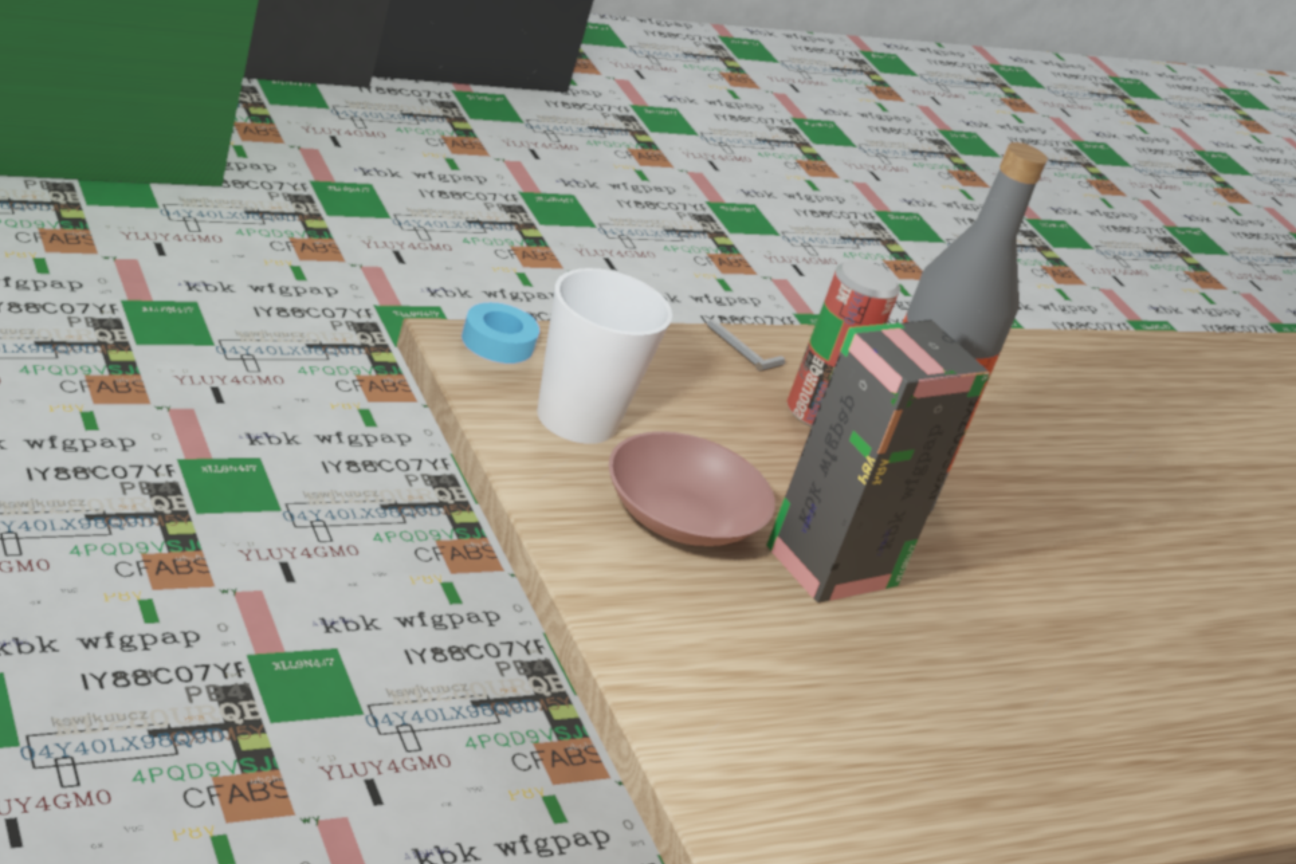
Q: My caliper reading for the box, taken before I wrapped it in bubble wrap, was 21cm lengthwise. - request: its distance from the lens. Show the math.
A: Real size ≈ 21.0 cm, as given
Edges: (813, 598), (932, 320)
Size in pixels = √((932 - 813)² + (598 - 320)²) = 302 px
Focal length ≈ 1990 px
Depth = focal length · real size / size in pixels = 1990 · 21.0 / 302 = 138.4 cm
